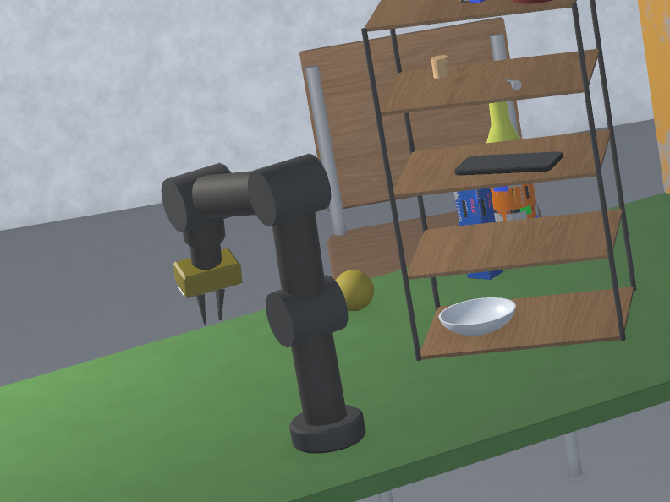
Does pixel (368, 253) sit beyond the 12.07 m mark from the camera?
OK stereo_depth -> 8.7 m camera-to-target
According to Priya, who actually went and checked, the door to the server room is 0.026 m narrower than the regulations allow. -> nope
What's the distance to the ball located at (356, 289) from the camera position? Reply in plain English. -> 6.96 m.
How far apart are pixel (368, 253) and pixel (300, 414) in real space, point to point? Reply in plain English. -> It comes to 2.42 m.
